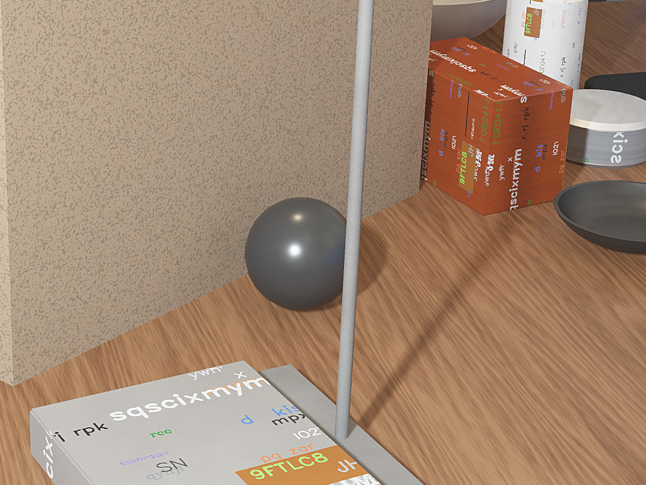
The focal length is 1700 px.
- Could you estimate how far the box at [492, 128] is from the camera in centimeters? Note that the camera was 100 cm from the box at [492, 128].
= 100
